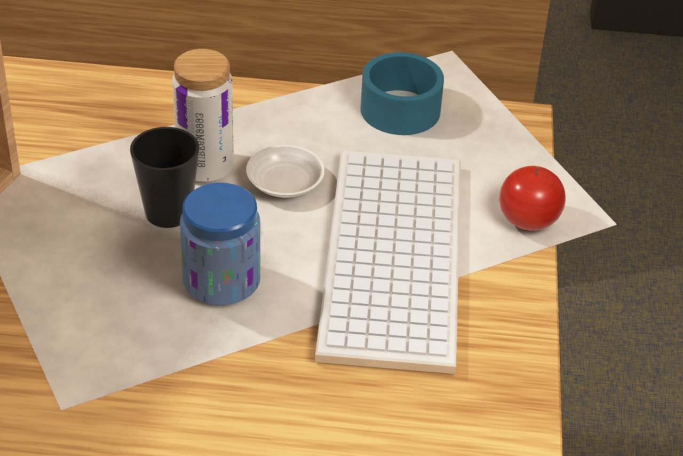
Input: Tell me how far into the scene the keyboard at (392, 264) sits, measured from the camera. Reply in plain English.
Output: It's 1.36 metres away.
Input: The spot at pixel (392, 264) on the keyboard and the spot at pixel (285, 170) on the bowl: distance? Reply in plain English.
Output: The distance is about 0.19 metres.
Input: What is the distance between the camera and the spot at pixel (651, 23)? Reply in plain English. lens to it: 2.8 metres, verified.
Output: That's 2.8 metres.
